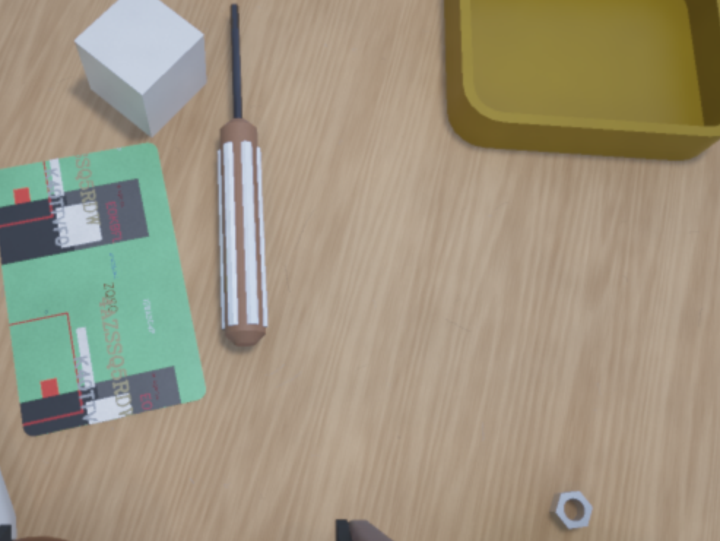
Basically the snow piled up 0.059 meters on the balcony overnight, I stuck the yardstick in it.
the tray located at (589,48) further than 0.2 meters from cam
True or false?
True.
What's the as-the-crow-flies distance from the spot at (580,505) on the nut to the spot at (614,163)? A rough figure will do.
0.11 meters.
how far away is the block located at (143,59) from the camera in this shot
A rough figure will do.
0.21 meters.
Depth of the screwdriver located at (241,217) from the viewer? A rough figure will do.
0.22 meters.
